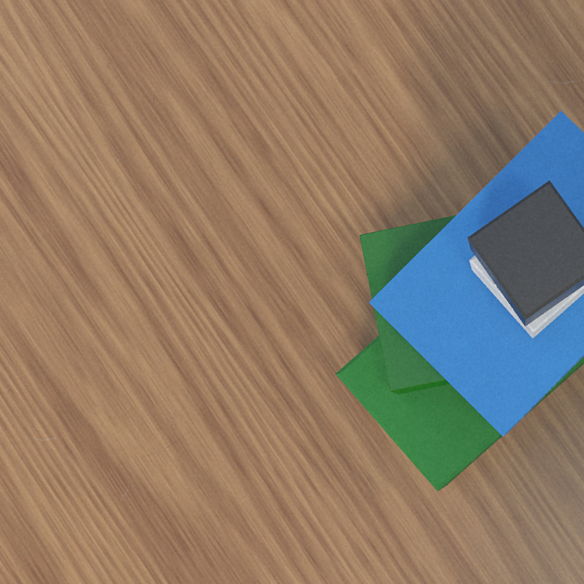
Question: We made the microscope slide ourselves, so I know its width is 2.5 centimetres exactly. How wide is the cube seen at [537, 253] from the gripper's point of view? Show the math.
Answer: Distance from the camera: about 45.3 cm
Edges: (494, 283), (580, 222)
Size in pixels = sqrt((580 - 494)^2 + (283 - 222)^2) = 105 px
Focal length: about 1570 px
Actual size = distance from the camera * size in pixels / focal length = 45.3 * 105 / 1570 = 3.0 cm
